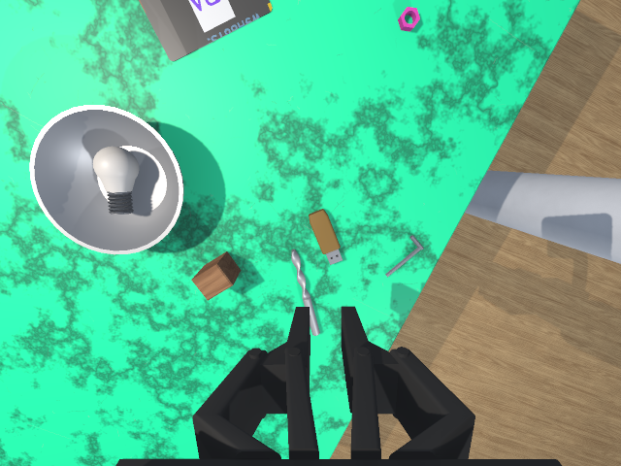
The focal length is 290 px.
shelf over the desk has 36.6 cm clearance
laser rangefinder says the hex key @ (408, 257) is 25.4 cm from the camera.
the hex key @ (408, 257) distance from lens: 25.4 cm
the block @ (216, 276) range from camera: 22 cm
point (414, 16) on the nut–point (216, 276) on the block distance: 23.5 cm
